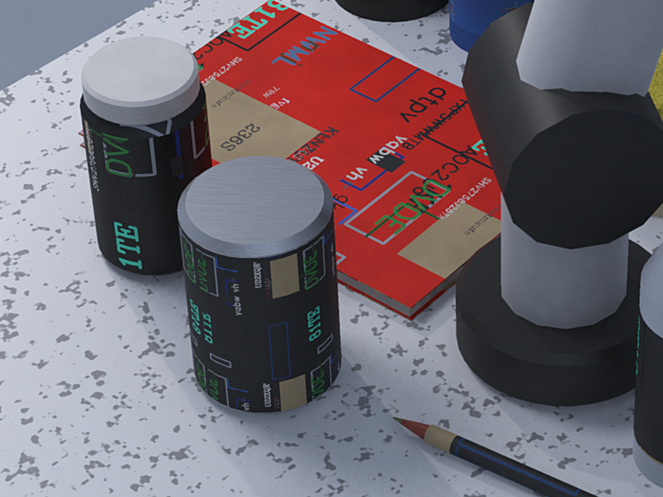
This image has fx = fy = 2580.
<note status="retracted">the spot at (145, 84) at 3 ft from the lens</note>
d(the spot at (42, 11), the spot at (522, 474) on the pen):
7 ft
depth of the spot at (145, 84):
4 ft
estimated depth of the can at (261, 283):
4 ft
